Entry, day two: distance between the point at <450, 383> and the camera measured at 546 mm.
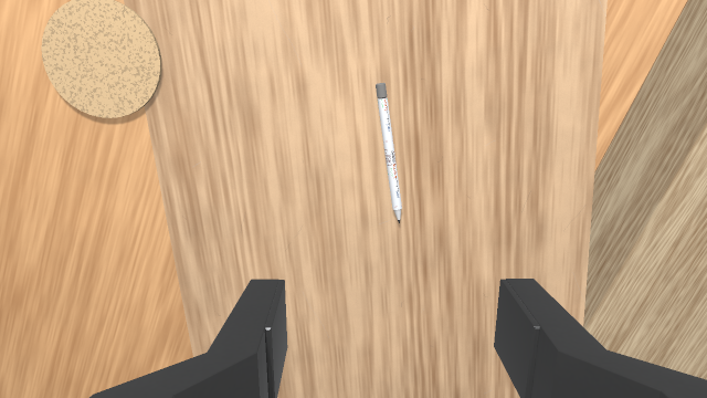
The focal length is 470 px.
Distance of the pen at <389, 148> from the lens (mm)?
About 458 mm.
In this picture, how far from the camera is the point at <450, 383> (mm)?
546 mm.
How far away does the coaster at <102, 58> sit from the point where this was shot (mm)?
About 436 mm.
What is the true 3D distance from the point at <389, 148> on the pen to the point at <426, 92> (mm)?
About 64 mm.
